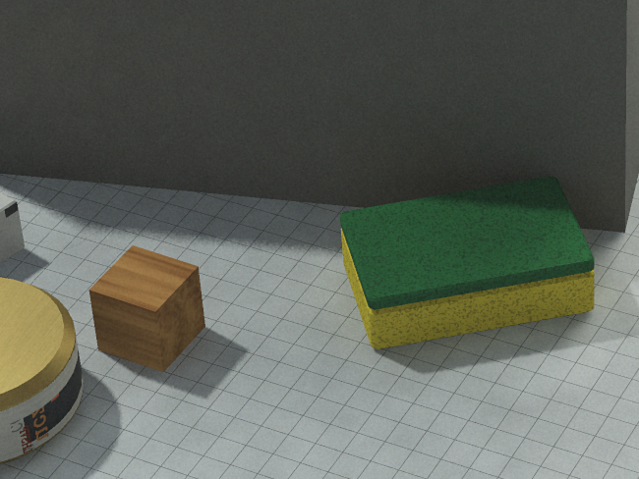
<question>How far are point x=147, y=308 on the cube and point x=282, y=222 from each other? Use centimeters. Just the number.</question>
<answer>11.1</answer>
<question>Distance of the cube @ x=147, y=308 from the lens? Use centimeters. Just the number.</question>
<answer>103.6</answer>
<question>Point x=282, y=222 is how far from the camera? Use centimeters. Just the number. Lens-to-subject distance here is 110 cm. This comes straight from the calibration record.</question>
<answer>110</answer>
